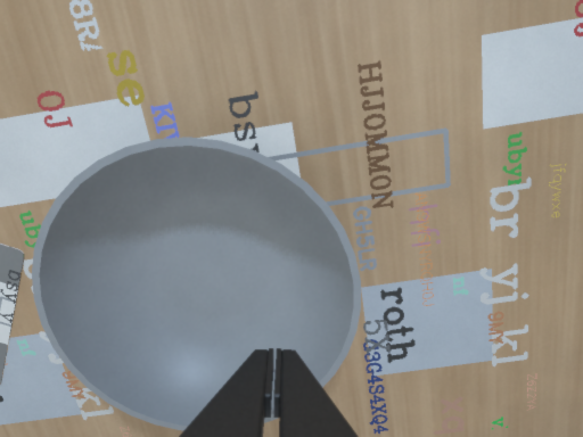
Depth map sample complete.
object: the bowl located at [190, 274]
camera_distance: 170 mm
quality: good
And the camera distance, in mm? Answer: 170
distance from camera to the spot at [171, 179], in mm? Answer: 149
